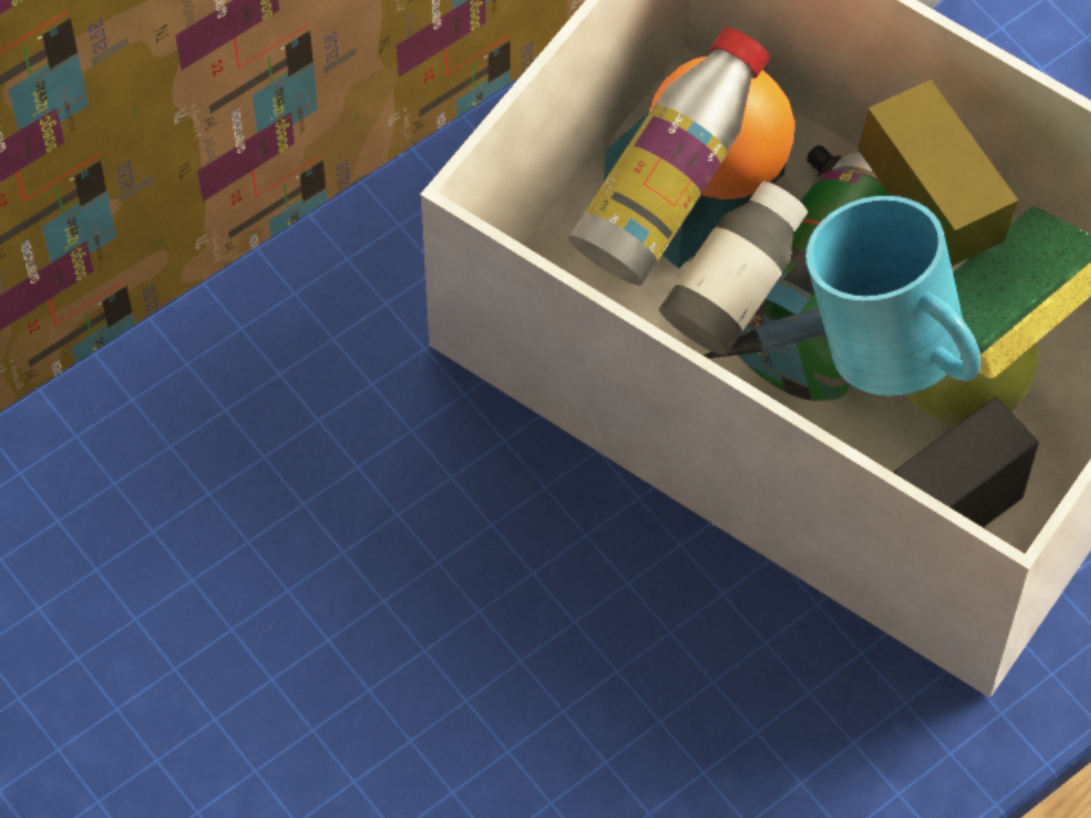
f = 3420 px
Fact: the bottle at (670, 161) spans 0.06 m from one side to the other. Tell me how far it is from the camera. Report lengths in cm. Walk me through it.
Real size = 6.0 cm (from the question)
Edges: (639, 128), (712, 176)
Size in pixels = √((712 − 639)² + (176 − 128)²) = 87 px
Depth = focal length × real size / size in pixels = 3420 × 6.0 / 87 = 235.9 cm
